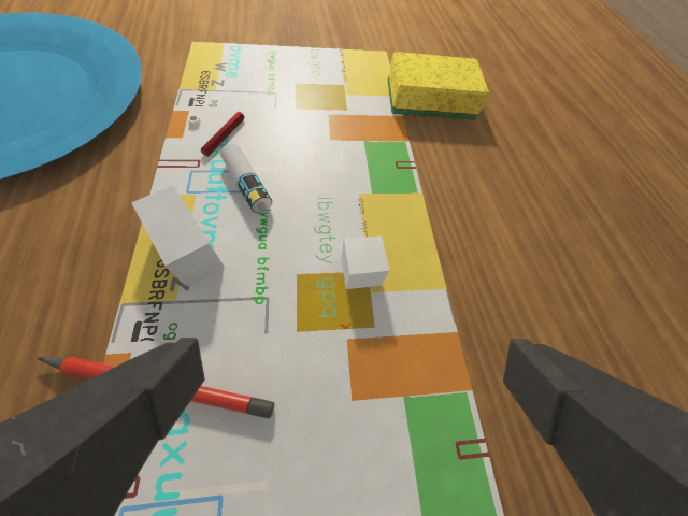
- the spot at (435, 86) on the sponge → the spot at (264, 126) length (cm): 17.4
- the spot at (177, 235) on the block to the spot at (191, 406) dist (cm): 10.5
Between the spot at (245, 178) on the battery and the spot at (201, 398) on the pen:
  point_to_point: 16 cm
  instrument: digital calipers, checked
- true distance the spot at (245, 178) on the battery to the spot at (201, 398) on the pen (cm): 16
